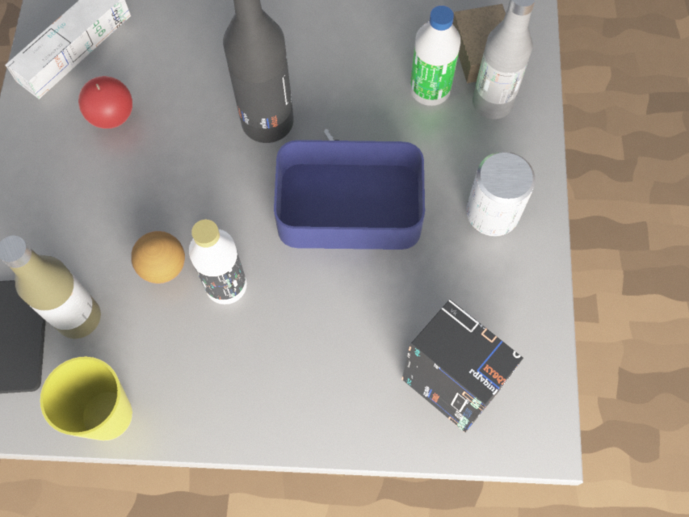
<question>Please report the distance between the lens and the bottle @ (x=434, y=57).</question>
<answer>43.6 in.</answer>
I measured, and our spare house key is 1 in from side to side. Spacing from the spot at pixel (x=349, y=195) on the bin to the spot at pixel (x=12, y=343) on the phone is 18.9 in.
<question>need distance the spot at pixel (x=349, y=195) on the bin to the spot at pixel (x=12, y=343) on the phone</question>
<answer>18.9 in.</answer>
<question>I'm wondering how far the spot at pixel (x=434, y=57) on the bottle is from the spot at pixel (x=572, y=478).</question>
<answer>22.3 in.</answer>
